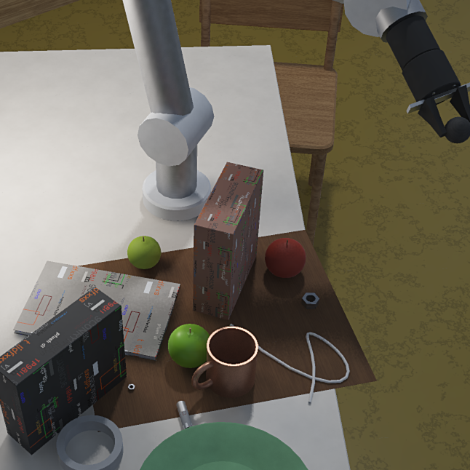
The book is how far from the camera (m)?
1.53 metres.
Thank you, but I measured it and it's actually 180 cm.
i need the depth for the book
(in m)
The depth is 1.8 metres.
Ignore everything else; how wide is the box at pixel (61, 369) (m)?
0.27 metres wide.
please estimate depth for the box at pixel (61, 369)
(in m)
1.47 metres.
